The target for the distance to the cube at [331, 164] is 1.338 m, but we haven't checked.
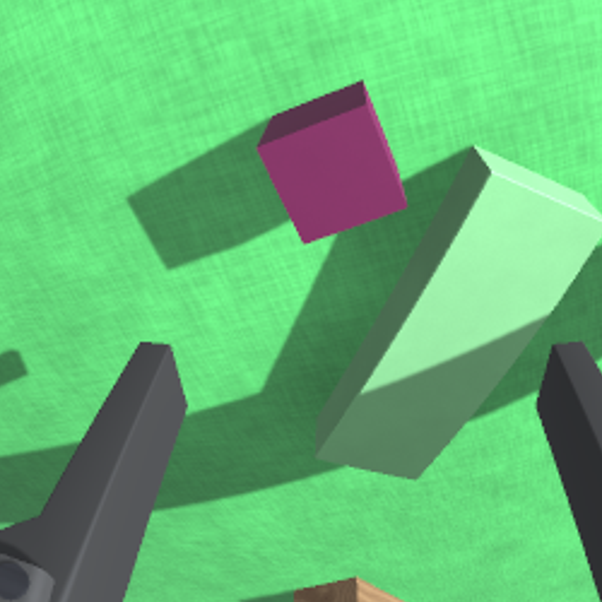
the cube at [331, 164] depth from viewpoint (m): 0.143
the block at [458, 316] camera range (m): 0.181
